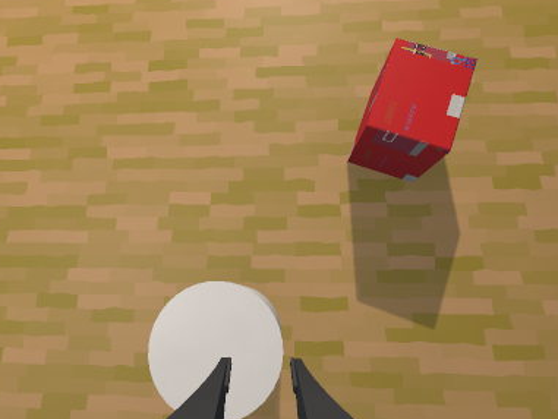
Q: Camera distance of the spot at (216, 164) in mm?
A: 242mm
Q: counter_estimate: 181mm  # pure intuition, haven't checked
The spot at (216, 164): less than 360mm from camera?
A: yep
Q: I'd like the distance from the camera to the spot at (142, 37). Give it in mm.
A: 273mm
